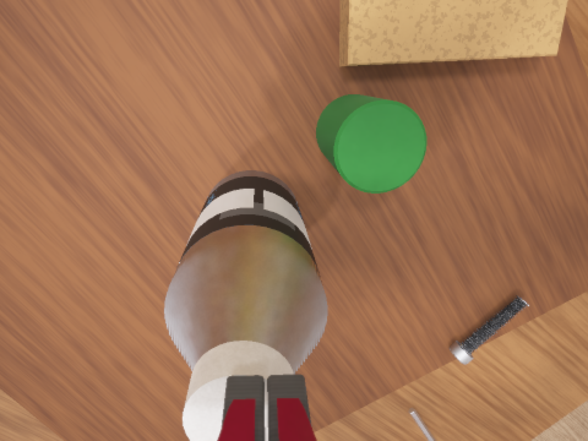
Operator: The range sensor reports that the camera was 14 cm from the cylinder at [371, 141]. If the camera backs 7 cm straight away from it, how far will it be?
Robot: 21 cm.
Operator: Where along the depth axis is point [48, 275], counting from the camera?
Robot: 20 cm.
